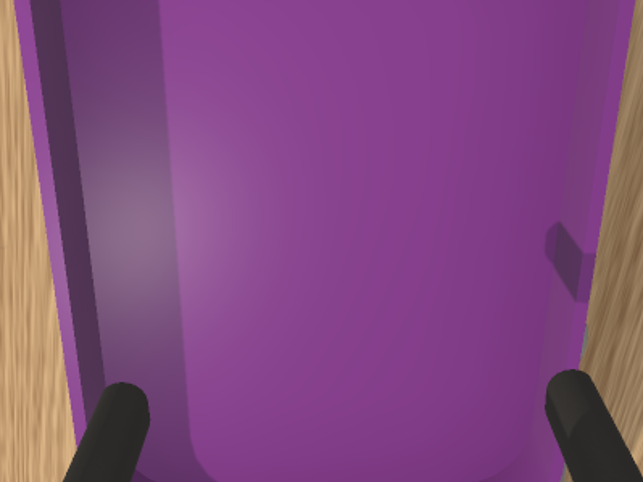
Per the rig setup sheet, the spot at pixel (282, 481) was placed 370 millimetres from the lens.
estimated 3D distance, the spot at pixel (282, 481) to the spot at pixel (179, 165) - 159 millimetres
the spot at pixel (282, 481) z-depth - 370 millimetres
